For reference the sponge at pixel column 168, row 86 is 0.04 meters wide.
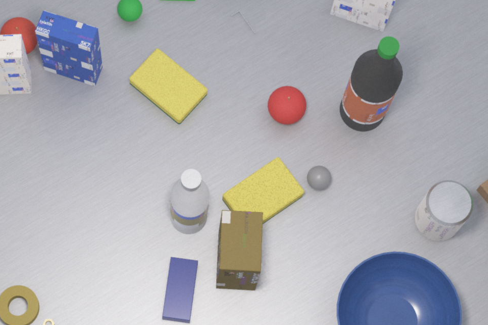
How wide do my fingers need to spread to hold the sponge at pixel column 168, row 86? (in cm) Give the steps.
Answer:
True size ≈ 4.0 cm (given)
So the width is 4.0 cm.
